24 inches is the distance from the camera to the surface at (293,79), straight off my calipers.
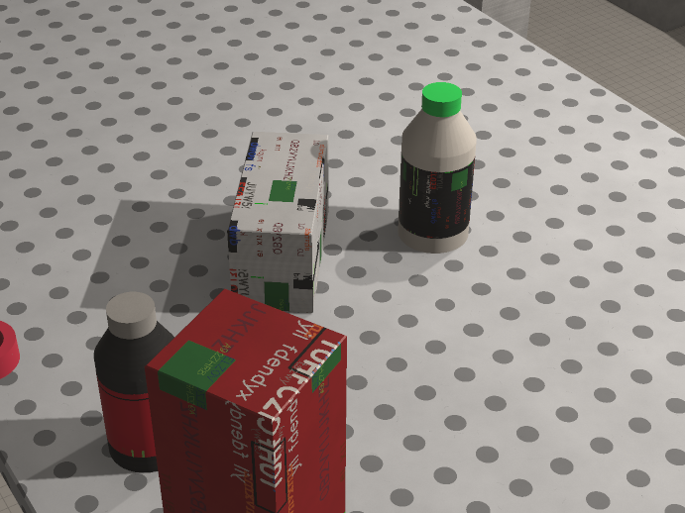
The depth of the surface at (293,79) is 24 inches.
